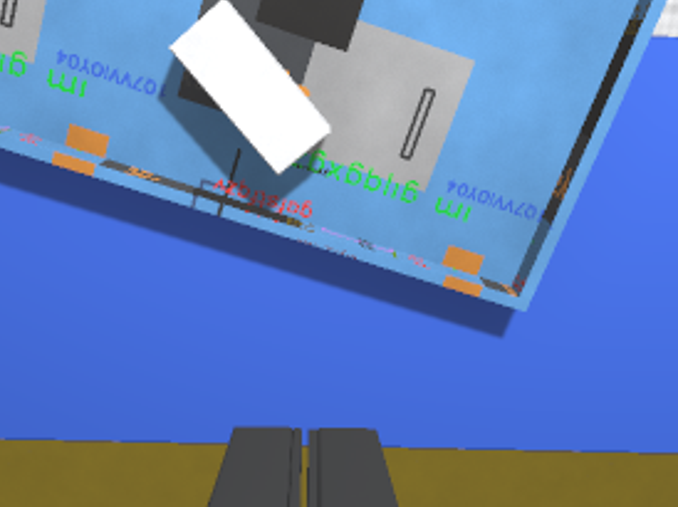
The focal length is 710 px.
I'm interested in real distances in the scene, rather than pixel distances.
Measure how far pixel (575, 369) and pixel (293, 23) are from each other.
22.7 centimetres

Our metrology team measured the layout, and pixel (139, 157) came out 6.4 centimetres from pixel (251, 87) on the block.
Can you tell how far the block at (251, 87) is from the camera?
28.5 centimetres

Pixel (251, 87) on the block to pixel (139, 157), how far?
6.4 centimetres

